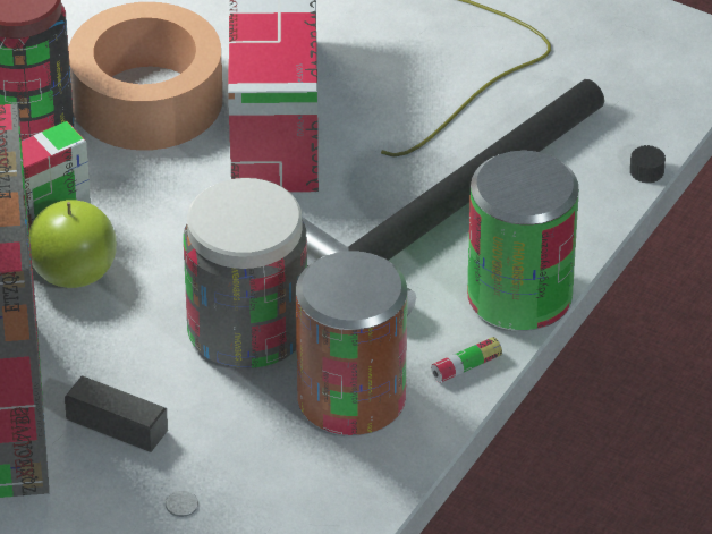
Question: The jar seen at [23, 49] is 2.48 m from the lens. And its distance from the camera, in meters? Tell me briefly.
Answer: Based on your figure, 2.48 m.

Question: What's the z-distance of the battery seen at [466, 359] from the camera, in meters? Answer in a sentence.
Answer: The depth is 2.39 m.

